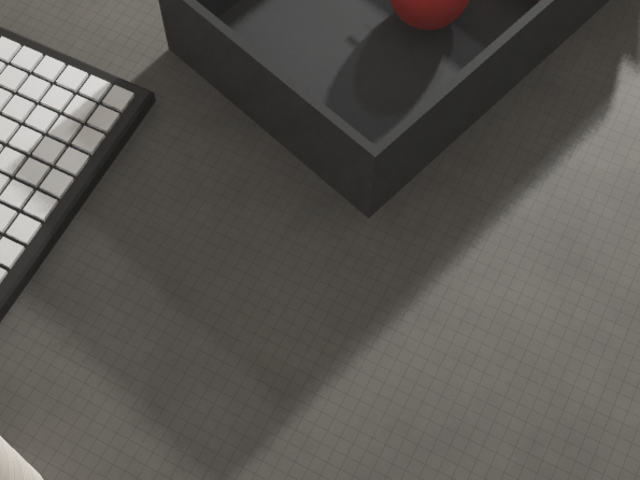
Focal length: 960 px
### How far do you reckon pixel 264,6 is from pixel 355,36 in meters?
0.073

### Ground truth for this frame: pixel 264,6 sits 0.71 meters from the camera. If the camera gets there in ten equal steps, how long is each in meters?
0.071

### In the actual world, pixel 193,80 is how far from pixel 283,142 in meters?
0.086

